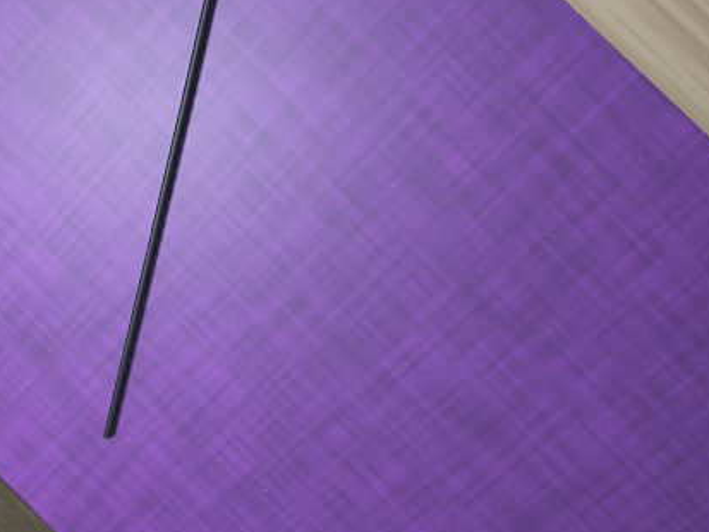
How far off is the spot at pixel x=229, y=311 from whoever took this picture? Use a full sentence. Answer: The distance between the lens and the spot at pixel x=229, y=311 is 0.366 meters.
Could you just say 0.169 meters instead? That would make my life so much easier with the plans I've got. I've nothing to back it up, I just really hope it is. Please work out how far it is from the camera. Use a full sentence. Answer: The depth of the spot at pixel x=229, y=311 is 0.366 meters.
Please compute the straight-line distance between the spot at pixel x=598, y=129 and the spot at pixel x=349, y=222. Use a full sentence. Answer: The straight-line distance between the spot at pixel x=598, y=129 and the spot at pixel x=349, y=222 is 0.099 meters.
